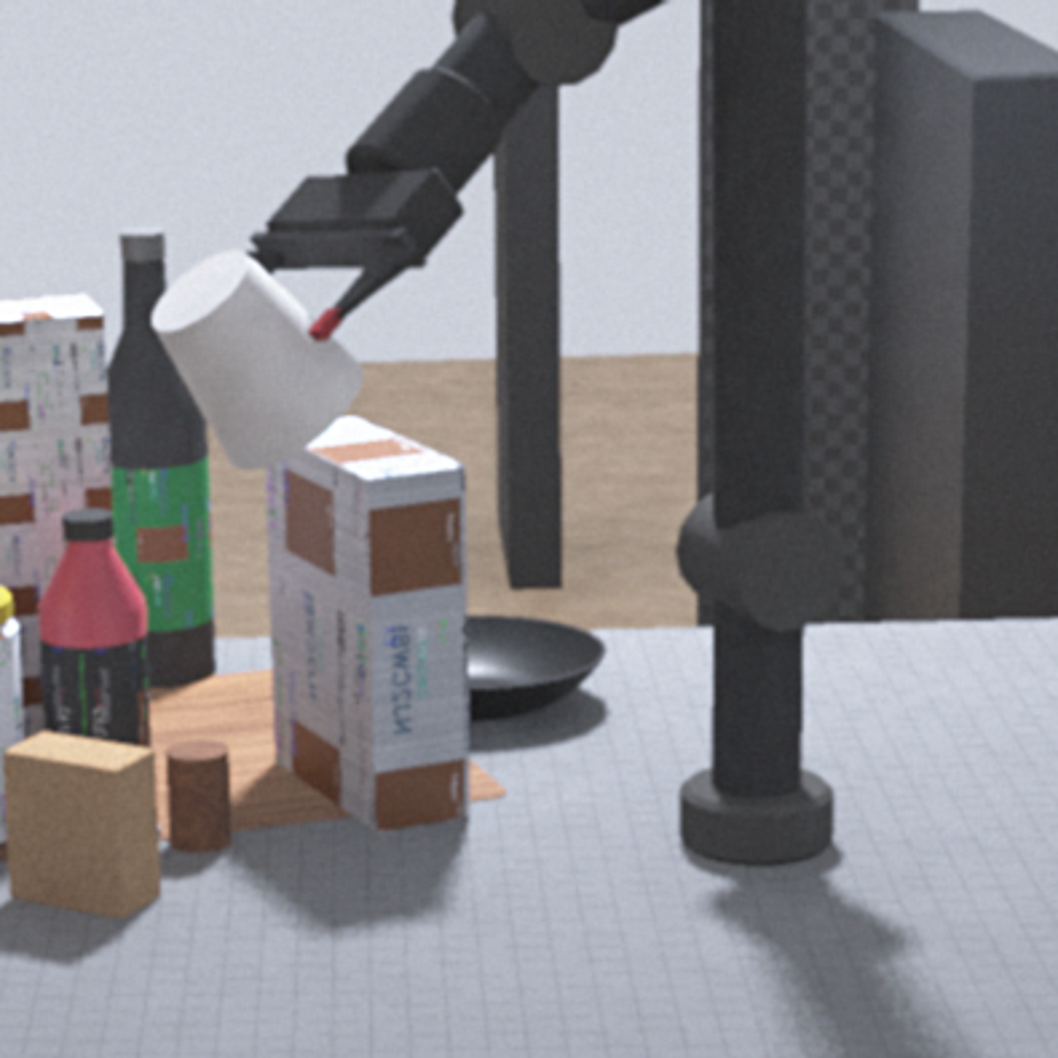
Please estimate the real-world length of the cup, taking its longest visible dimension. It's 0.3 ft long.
0.3 ft, as you mentioned.
